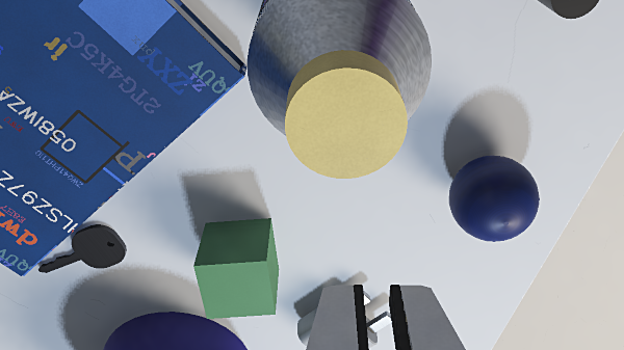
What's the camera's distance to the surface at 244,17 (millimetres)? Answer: Around 249 millimetres
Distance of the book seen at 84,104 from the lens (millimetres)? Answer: Around 256 millimetres
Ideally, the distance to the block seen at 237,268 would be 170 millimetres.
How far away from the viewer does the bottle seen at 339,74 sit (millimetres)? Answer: Around 128 millimetres
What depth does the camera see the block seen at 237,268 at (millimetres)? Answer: Around 277 millimetres
